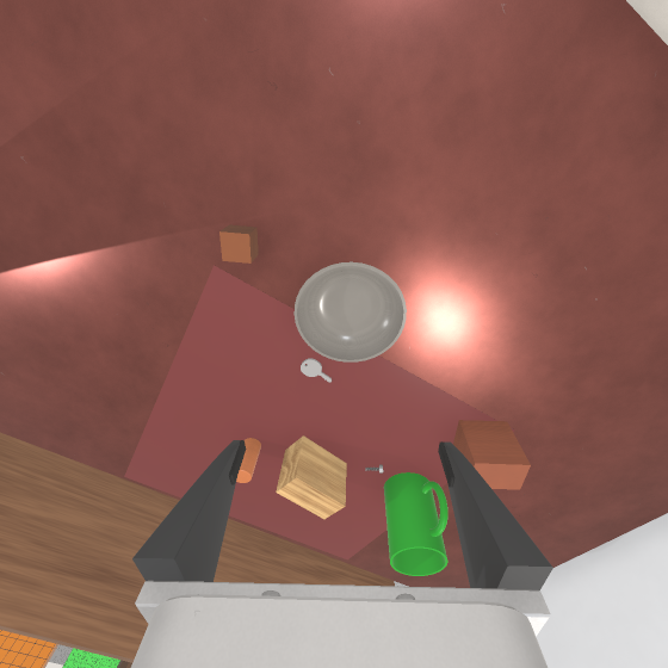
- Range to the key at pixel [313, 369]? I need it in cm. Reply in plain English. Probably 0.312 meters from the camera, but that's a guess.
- Estimated at 41.6 cm.
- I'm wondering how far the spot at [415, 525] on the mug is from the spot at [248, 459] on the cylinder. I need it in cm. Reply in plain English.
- 24.2 cm or so.
